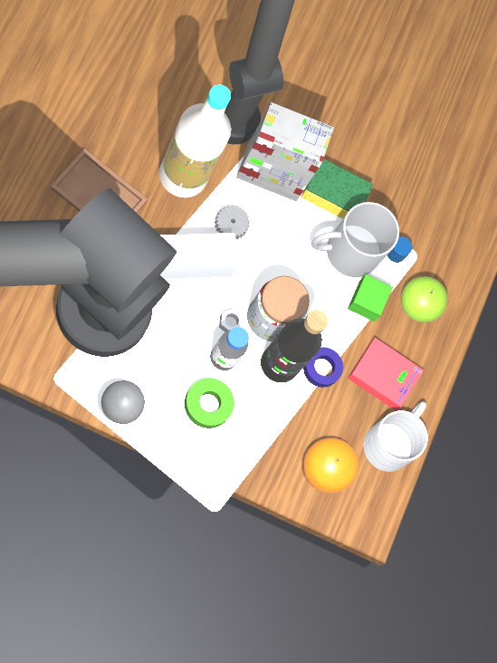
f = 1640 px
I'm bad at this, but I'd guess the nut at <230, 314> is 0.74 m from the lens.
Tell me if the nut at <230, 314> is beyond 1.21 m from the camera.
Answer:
Yes
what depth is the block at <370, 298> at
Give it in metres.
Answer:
About 2.49 m
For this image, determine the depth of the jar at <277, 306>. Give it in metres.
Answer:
About 2.38 m
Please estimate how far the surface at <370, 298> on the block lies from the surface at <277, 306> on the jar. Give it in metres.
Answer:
About 0.18 m
